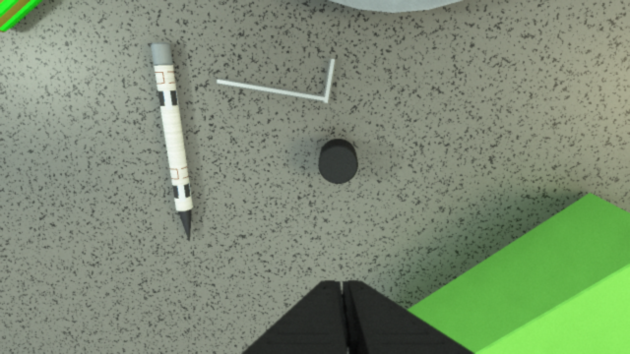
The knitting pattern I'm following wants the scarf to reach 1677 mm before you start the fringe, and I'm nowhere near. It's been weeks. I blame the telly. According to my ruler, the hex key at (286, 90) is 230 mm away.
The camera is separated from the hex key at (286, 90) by 230 mm.
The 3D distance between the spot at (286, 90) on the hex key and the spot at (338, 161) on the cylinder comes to 54 mm.
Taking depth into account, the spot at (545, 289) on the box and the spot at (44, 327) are 353 mm apart.
